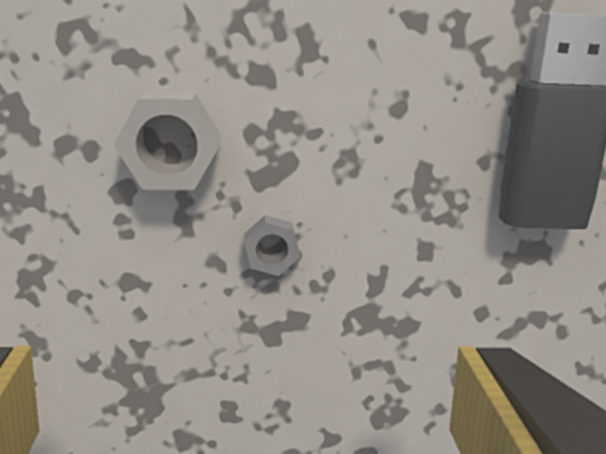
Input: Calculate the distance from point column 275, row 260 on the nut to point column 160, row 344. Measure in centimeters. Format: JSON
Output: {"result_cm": 3.1}
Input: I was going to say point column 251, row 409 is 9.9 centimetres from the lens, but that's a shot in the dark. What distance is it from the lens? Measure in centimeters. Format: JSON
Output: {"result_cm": 14.9}
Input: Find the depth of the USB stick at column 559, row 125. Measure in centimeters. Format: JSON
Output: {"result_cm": 12.5}
